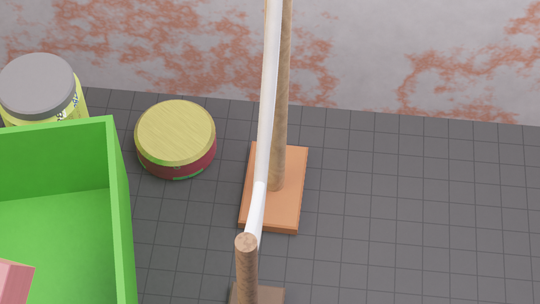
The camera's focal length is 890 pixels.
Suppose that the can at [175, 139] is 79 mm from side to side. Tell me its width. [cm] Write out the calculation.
True size ≈ 7.9 cm (as stated)
So the width is 7.9 cm.
